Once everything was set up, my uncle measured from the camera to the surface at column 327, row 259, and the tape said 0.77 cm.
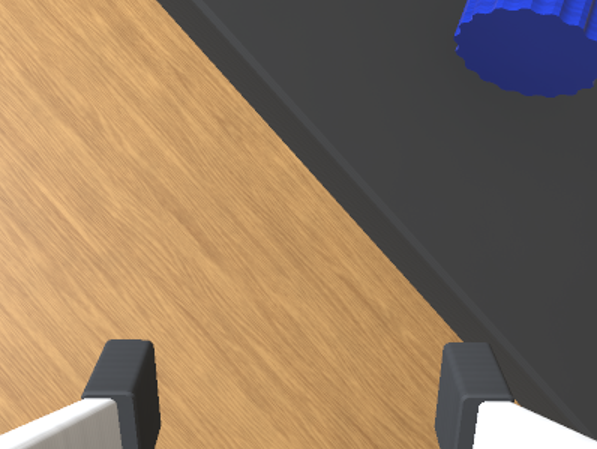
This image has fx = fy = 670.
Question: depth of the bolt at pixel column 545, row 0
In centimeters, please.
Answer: 19.3 cm

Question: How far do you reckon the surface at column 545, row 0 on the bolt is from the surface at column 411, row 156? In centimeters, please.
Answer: 6.3 cm

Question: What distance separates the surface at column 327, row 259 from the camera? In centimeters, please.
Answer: Roughly 114.5 cm. The 0.77 cm figure must have the wrong number or unit.

